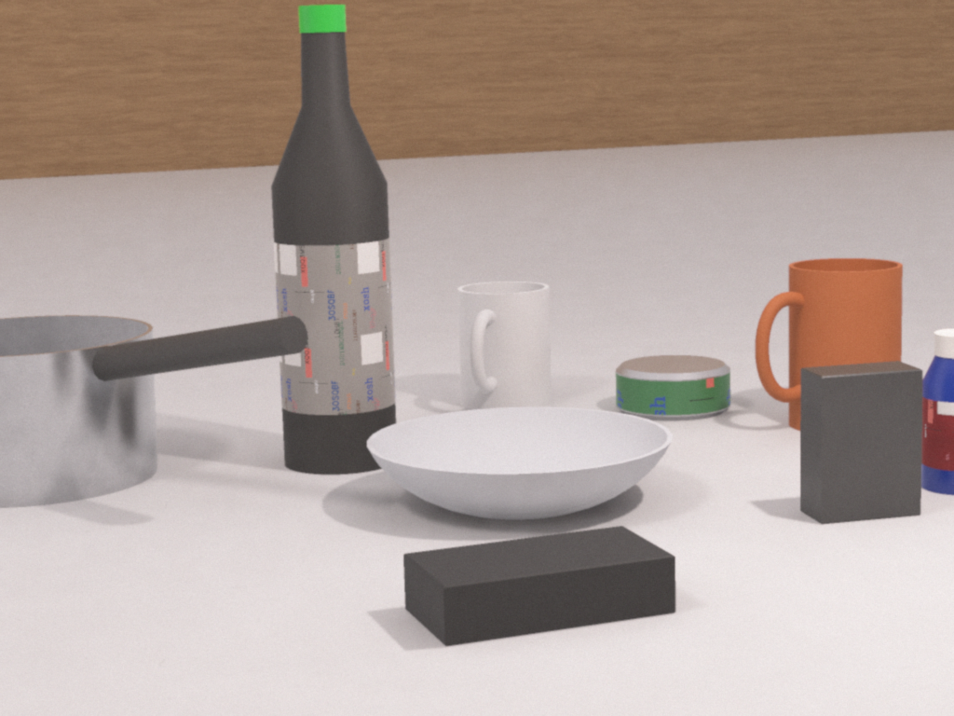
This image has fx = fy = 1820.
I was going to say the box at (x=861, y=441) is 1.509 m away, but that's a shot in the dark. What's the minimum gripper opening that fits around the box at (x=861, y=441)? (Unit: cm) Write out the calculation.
Distance from the camera ≈ 104.0 cm
Edges: (800, 442), (921, 442)
Size in pixels = 921 − 800 = 121 px
Actual size = distance from the camera × size in pixels ÷ focal length = 104.0 × 121 ÷ 1820 = 6.9 cm
